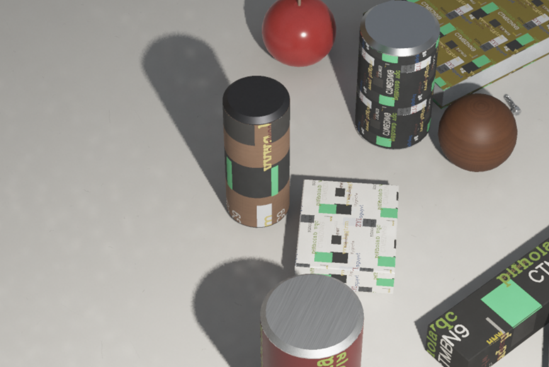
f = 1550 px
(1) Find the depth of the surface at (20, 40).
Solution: about 1.447m
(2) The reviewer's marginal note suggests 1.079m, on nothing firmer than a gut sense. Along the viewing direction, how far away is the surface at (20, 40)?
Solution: about 1.447m
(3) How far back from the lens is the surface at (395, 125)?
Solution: about 1.326m
